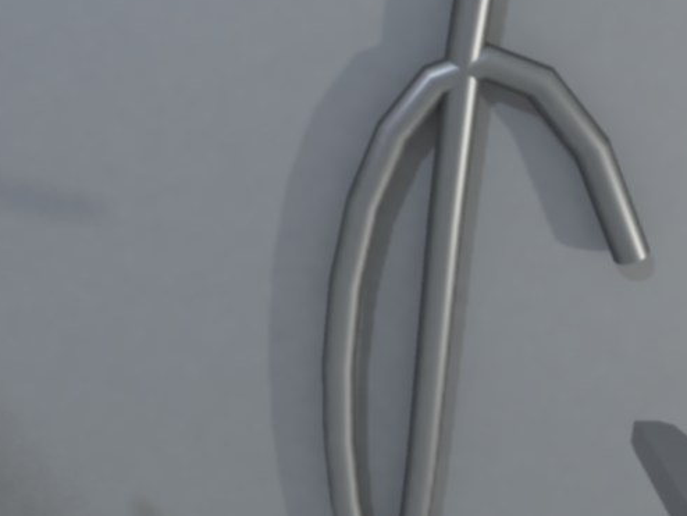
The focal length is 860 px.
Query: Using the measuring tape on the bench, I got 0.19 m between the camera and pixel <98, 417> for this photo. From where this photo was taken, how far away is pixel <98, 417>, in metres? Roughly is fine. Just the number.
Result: 0.19
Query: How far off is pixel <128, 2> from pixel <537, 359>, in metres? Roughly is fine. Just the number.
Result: 0.11
